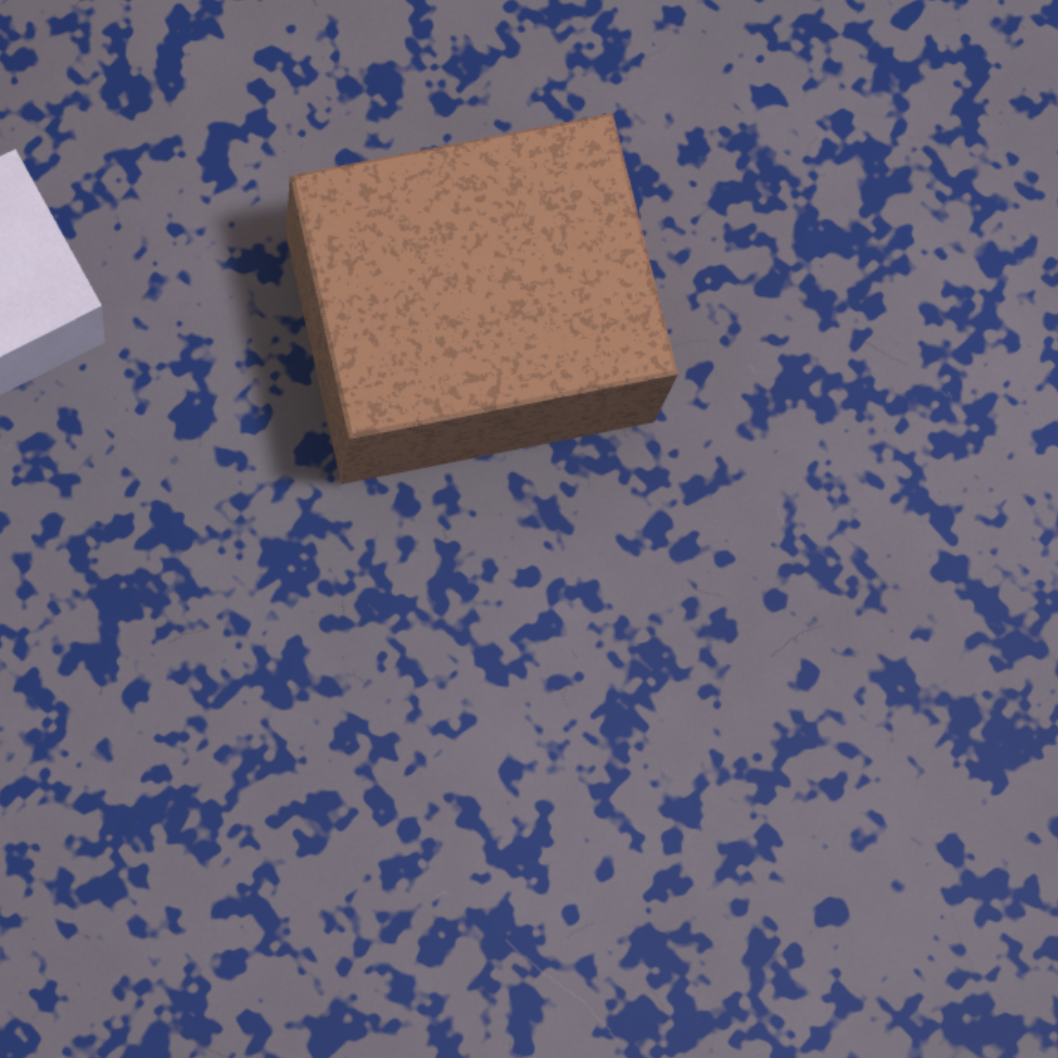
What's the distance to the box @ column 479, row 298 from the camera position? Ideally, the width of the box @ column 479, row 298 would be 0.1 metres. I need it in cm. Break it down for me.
True span ≈ 6.9 cm
Edges: (308, 331), (650, 263)
Apparent span = √((650 - 308)² + (331 - 263)²) = 349 px
Focal length ≈ 3240 px
Depth = focal length · true span / apparent span = 3240 · 6.9 / 349 = 64.1 cm
